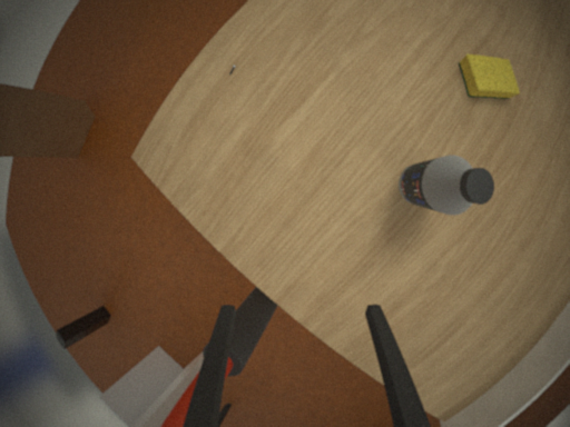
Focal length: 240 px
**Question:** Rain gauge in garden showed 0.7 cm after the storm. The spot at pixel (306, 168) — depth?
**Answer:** 35.5 cm

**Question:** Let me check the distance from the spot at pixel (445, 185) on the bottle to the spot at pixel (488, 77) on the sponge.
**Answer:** 25 cm

